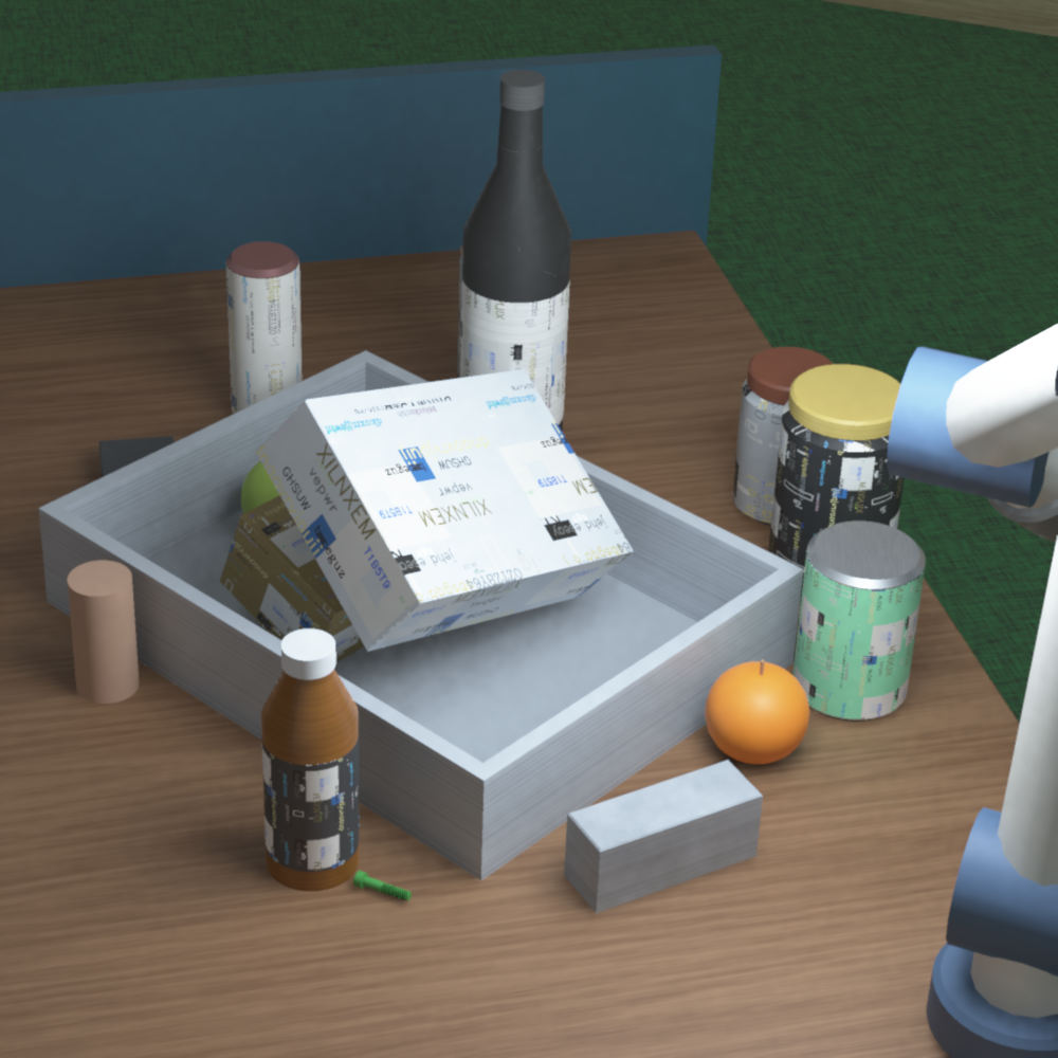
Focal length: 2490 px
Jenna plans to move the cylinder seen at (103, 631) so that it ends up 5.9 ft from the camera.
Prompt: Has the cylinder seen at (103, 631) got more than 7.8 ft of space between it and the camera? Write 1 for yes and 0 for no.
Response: 0

